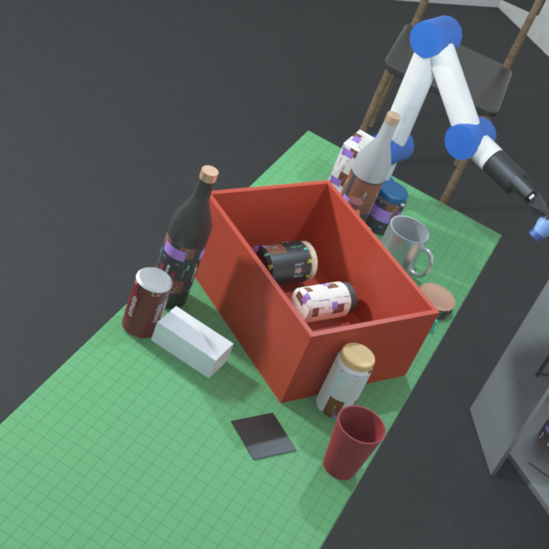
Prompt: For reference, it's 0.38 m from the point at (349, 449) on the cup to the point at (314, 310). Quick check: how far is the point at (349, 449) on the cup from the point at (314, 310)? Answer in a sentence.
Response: A string stretched from the point at (349, 449) on the cup to the point at (314, 310) would measure 0.38 m.

